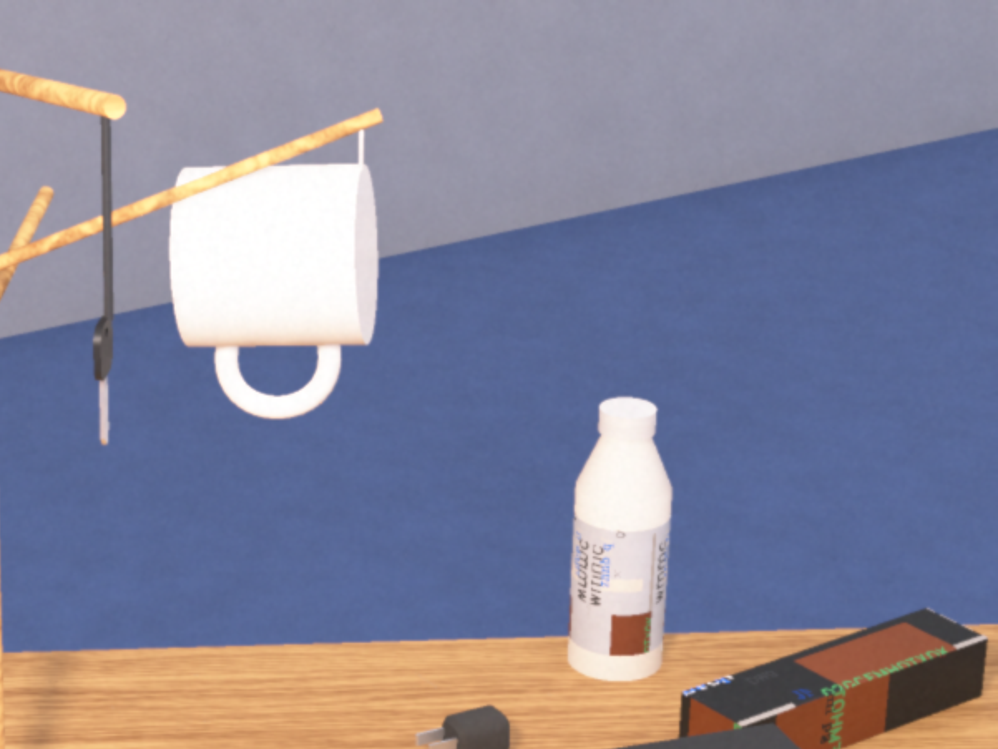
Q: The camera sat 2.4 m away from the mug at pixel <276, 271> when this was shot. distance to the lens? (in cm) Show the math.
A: Distance from the camera = 240.0 cm (given)
No estimate is needed, so the answer is 240.0 cm.
